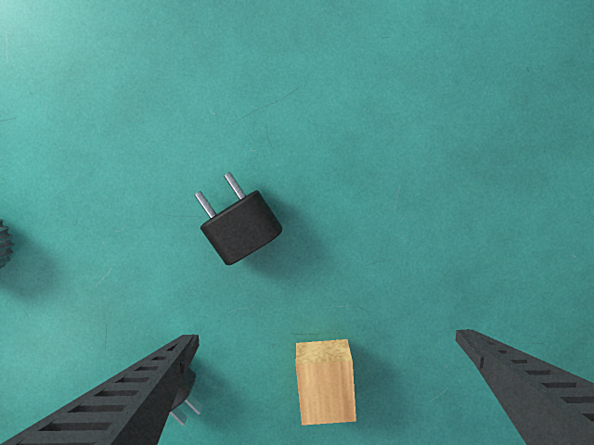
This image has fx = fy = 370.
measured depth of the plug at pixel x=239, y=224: 188mm
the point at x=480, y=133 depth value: 198mm
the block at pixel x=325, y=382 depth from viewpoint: 208mm
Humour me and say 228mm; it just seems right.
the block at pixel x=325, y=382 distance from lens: 208mm
